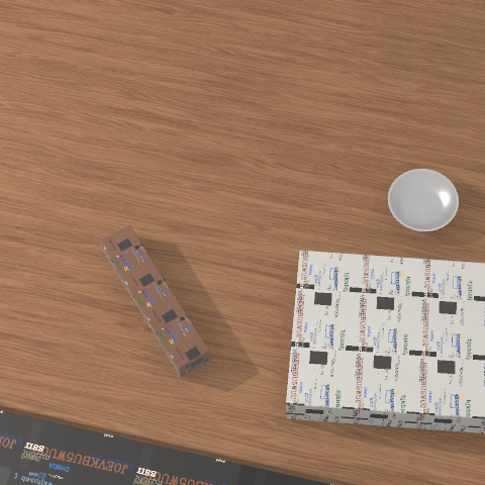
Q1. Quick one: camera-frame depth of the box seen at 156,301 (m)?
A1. ~1.39 m

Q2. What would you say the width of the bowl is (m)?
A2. ~0.09 m

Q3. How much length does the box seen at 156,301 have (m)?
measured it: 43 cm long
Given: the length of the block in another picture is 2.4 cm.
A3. 0.43 m

